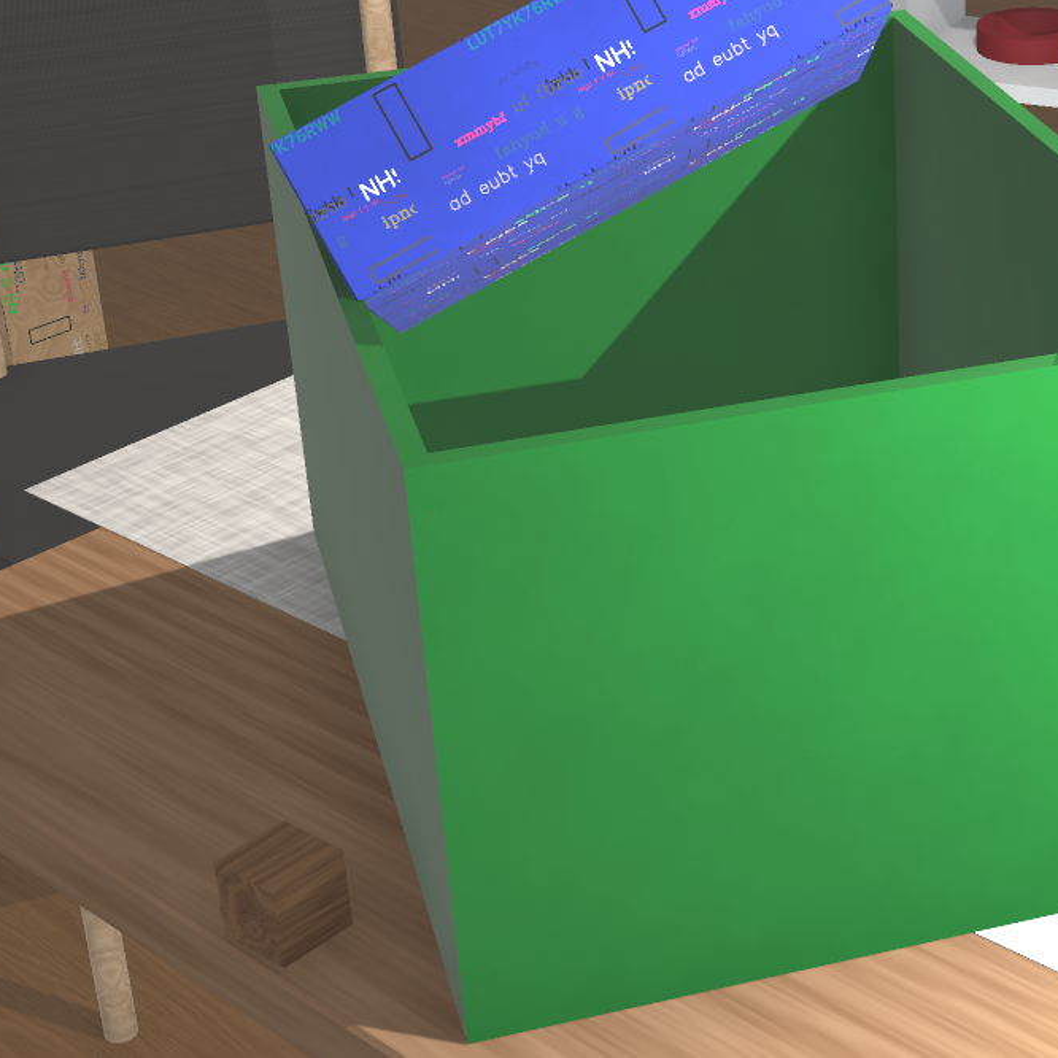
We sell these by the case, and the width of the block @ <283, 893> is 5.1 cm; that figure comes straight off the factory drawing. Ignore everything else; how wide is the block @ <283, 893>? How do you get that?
True size ≈ 5.1 cm (your figure)
So the width is 5.1 cm.
